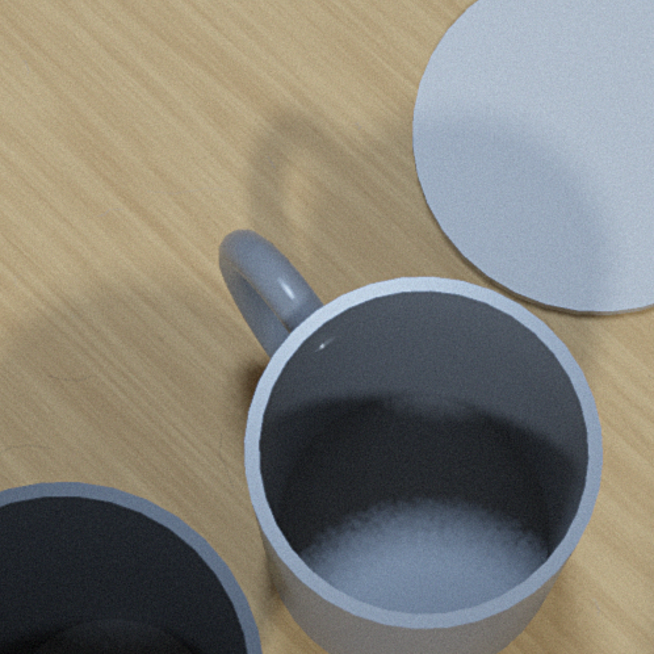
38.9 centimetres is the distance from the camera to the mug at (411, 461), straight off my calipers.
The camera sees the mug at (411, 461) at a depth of 38.9 centimetres.
